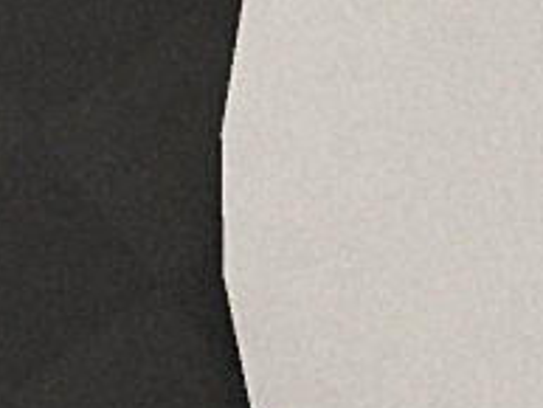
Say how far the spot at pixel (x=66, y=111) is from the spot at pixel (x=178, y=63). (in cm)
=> ~2 cm
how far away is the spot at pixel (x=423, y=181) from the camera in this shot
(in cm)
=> 19.2 cm.
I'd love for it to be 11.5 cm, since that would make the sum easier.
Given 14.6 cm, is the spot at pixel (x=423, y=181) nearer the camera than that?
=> No.
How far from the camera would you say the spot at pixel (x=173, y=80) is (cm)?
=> The spot at pixel (x=173, y=80) sits about 19.6 cm away.
